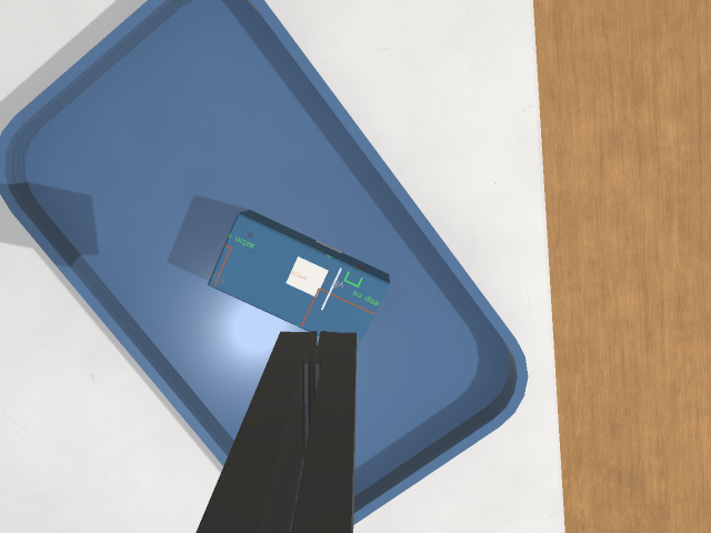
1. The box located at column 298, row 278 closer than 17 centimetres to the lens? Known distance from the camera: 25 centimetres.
no
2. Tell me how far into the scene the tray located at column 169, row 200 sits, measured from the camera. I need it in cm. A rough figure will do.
27 centimetres
